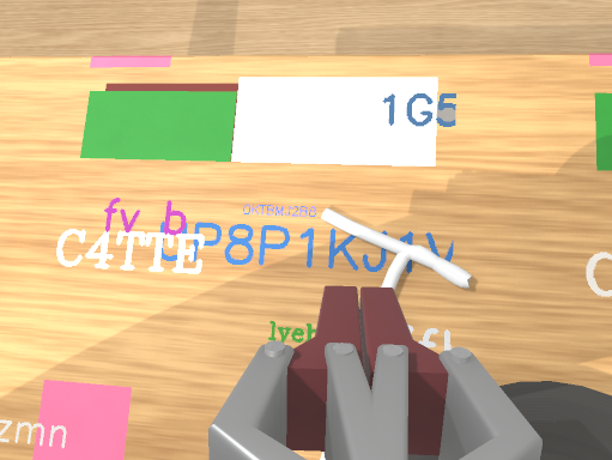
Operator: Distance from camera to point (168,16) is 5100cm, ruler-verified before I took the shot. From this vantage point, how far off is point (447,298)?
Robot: 27.5cm
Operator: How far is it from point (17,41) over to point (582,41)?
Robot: 111.2cm
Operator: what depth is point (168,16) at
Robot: It looks closer to 113cm, so I'd double-check that 5100cm.
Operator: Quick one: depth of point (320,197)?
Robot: 29.4cm
